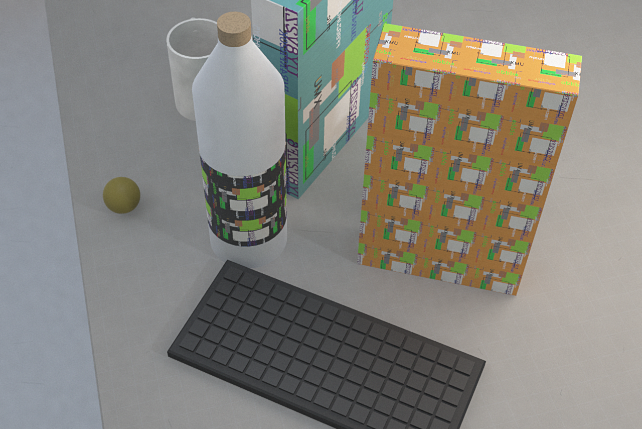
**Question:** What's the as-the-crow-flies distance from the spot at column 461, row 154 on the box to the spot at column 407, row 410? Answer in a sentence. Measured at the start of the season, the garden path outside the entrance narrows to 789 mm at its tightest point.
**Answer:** The vector from the spot at column 461, row 154 on the box to the spot at column 407, row 410 has a length of 255 mm.

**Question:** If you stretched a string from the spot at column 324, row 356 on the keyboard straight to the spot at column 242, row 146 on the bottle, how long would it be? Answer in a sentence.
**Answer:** The spot at column 324, row 356 on the keyboard and the spot at column 242, row 146 on the bottle are 232 mm apart.

